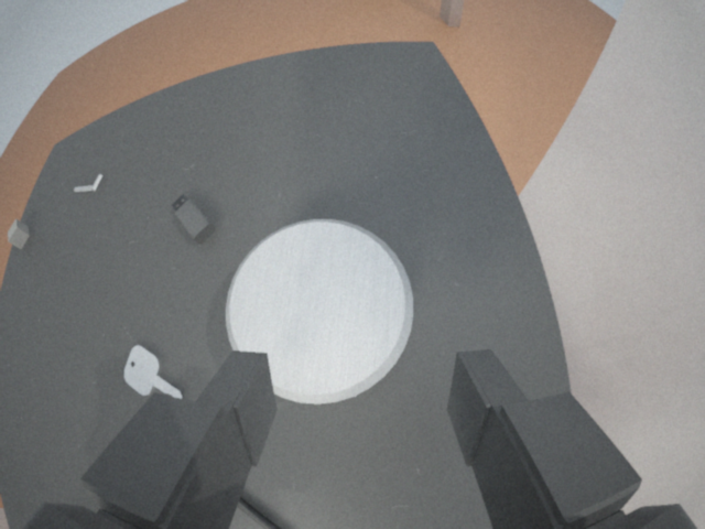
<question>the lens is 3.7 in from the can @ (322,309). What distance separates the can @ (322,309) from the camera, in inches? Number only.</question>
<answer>3.7</answer>
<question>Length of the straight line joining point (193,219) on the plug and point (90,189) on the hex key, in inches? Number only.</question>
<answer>4.9</answer>
